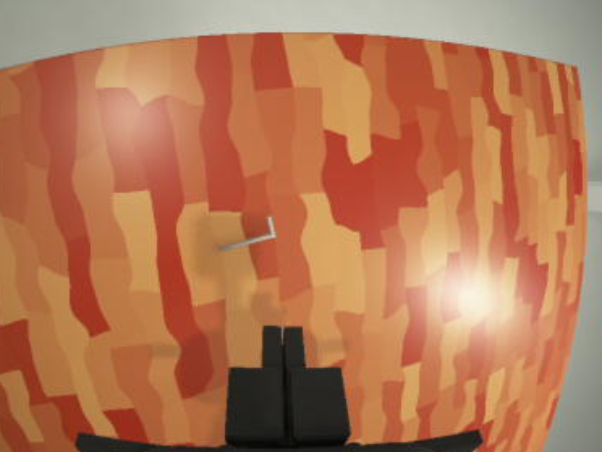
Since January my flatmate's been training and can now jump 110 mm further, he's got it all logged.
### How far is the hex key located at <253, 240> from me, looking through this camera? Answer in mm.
The depth of the hex key located at <253, 240> is 243 mm.

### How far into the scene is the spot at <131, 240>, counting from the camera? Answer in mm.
Measured from the camera, the spot at <131, 240> is 220 mm away.

